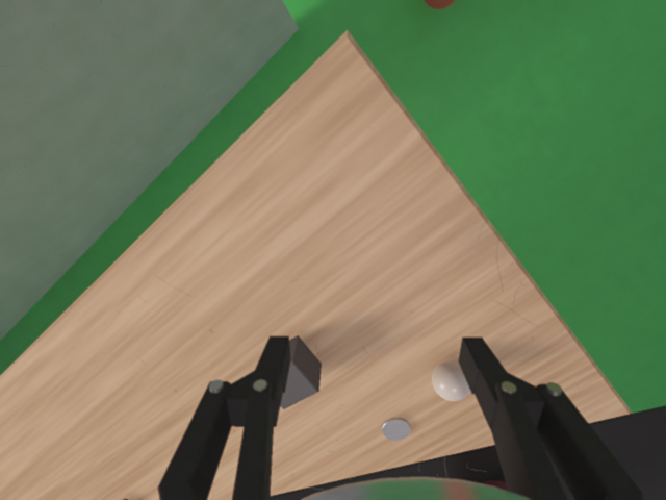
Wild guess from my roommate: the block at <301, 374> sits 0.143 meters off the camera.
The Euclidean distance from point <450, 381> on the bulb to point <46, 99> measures 0.443 meters.
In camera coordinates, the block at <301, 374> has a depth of 0.189 meters.
